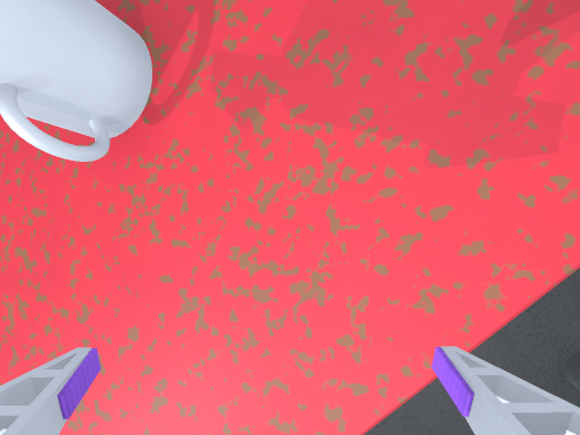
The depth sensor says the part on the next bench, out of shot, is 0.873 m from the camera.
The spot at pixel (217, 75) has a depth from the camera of 0.257 m.
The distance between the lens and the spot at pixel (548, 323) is 0.846 m.
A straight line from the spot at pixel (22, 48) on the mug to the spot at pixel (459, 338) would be 0.285 m long.
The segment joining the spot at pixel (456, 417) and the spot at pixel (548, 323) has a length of 0.32 m.
